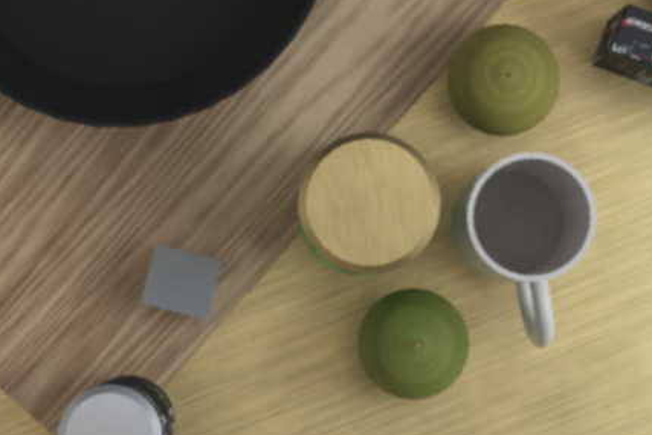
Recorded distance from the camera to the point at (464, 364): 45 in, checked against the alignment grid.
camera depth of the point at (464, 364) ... 45 in
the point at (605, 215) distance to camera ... 47 in
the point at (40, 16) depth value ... 46 in
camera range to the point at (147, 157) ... 46 in
